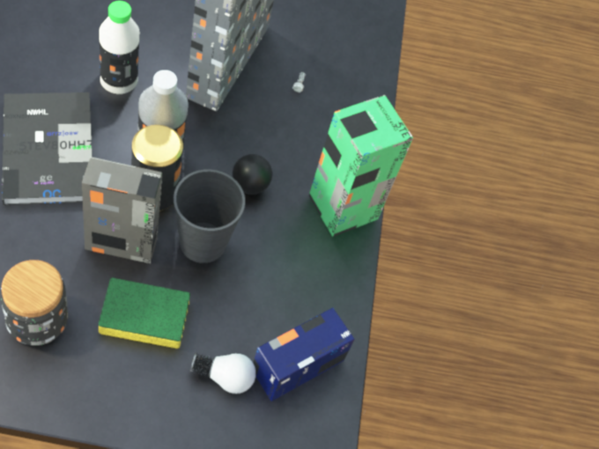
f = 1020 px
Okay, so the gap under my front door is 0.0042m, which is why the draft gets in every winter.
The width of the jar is 0.07m.
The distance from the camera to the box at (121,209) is 1.26m.
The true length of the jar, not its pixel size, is 0.11m.
